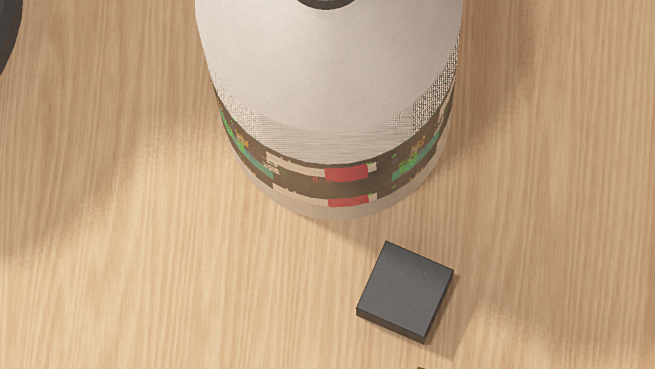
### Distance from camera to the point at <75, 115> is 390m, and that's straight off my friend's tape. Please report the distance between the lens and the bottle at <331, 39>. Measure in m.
Around 1.29m

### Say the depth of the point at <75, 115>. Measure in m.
That 390m doesn't fit this picture. I'd estimate 1.57m.

